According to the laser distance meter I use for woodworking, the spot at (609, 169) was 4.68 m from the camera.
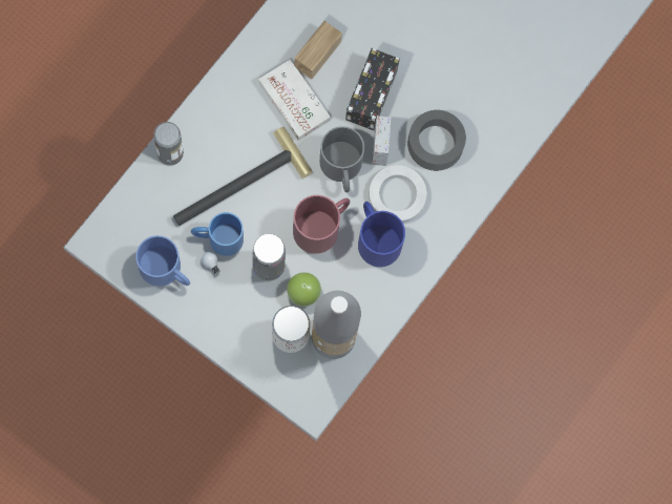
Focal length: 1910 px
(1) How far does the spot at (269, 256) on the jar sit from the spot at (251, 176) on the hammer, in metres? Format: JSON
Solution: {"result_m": 0.23}
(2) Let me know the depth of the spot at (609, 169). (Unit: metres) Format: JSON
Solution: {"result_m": 4.68}
